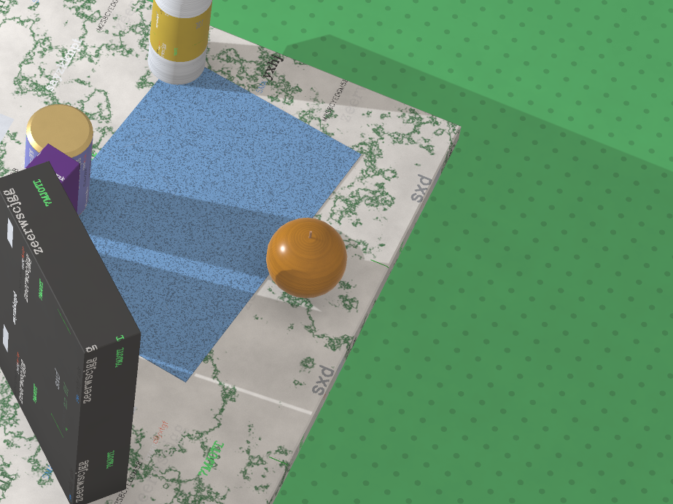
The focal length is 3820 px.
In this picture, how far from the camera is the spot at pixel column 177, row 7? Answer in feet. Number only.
12.6
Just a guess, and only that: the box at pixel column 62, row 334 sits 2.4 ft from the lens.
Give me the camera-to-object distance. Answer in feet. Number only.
11.4
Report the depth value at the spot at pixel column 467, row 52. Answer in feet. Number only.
16.9
